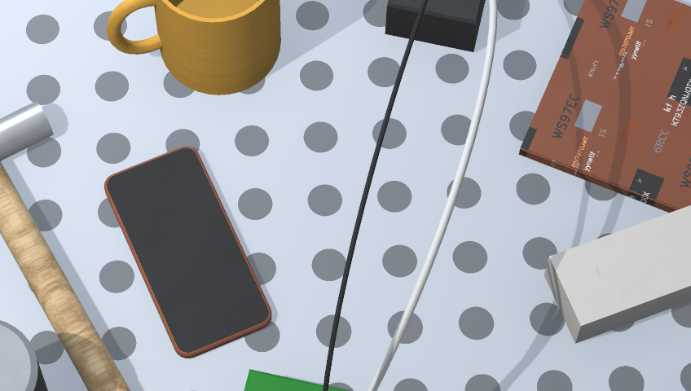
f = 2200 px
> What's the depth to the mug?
1.53 m.
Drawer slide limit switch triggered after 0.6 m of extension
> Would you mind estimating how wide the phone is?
0.07 m.
